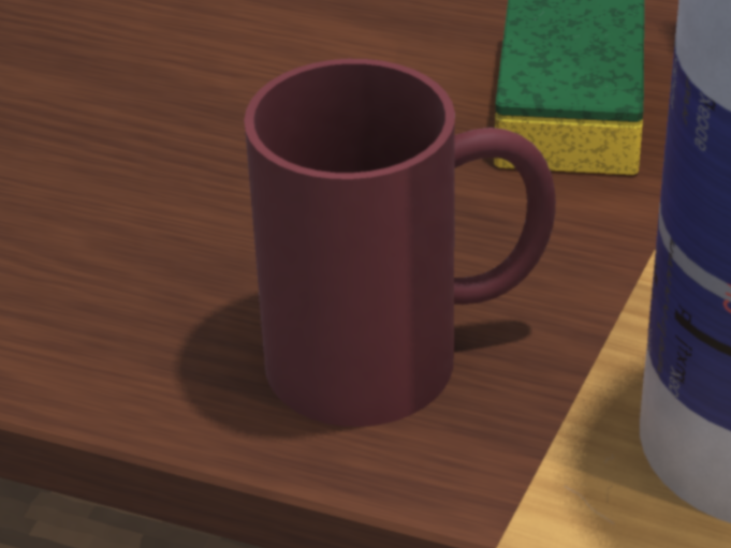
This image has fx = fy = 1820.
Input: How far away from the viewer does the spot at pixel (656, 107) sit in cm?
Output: 76.8 centimetres
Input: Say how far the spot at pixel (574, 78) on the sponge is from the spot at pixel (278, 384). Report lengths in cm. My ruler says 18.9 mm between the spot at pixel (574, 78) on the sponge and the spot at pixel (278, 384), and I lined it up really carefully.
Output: That 18.9 mm doesn't fit this picture. I'd estimate 18.9 centimetres.
